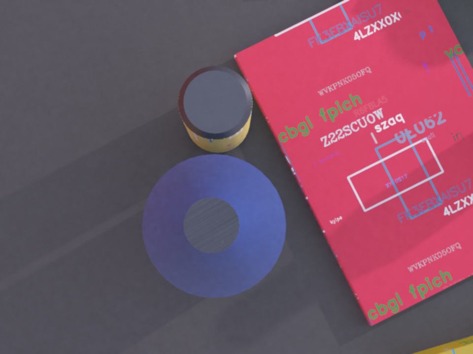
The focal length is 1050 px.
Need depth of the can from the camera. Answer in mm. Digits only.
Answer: 742
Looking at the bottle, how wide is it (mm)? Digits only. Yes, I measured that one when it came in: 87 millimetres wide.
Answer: 87
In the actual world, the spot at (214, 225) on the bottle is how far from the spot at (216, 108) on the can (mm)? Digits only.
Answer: 197
